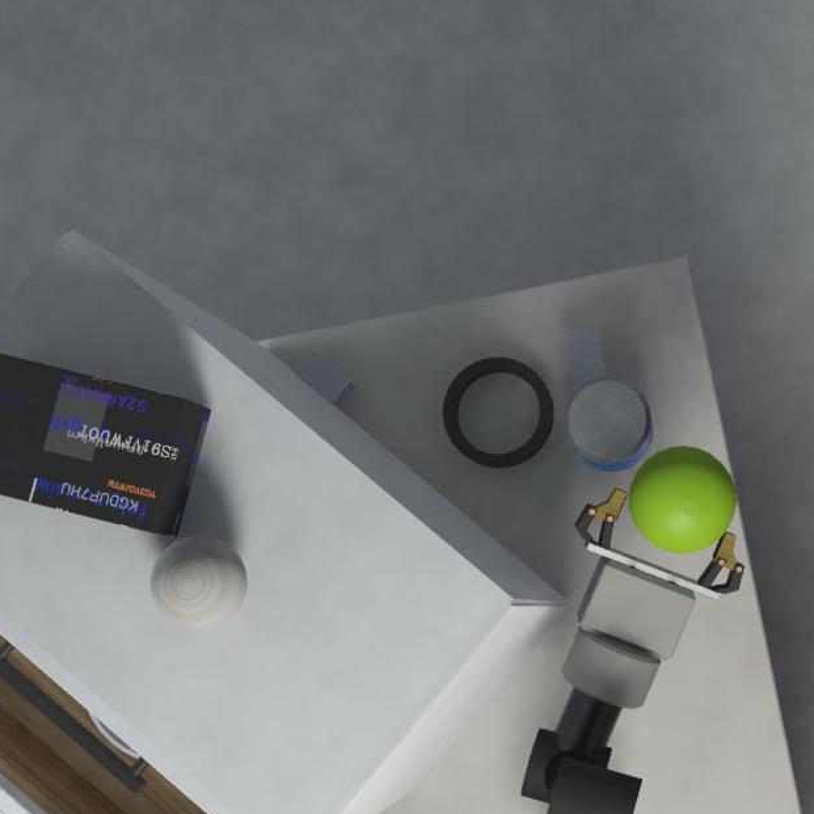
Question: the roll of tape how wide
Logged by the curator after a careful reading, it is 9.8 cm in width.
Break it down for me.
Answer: True size ≈ 9.8 cm (given)
No estimate is needed, so the answer is 9.8 cm.
